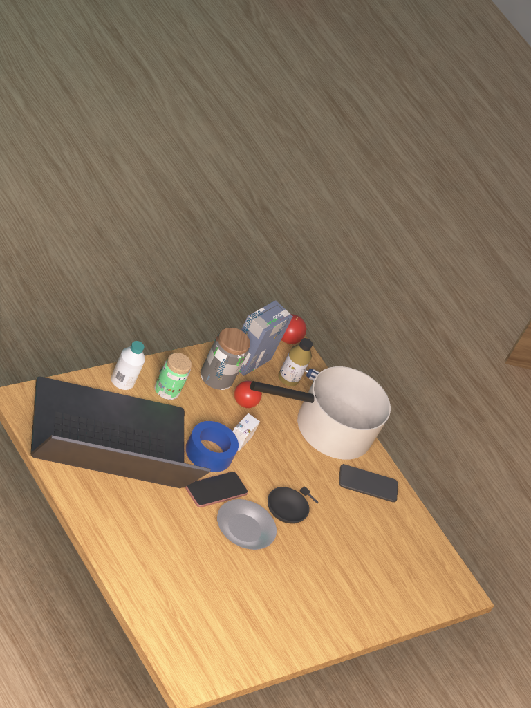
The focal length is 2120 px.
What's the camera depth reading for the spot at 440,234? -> 7.06 m
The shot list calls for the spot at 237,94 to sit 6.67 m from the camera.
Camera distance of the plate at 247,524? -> 4.83 m
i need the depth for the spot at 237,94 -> 7.2 m
